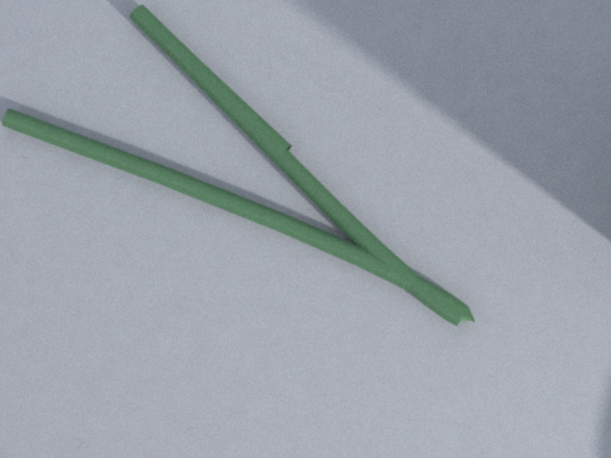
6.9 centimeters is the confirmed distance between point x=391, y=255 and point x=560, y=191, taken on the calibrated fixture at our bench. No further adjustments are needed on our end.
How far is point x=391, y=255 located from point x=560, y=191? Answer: 6.9 centimeters.
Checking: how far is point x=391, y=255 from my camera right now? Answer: About 51.8 centimeters.
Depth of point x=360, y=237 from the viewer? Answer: About 51.9 centimeters.
